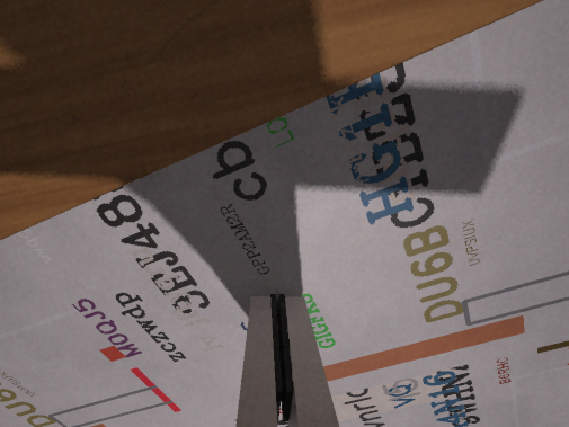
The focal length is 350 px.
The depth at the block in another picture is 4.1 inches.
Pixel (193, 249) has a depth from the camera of 4.3 inches.
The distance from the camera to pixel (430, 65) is 3.4 inches.
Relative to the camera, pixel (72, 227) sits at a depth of 4.1 inches.
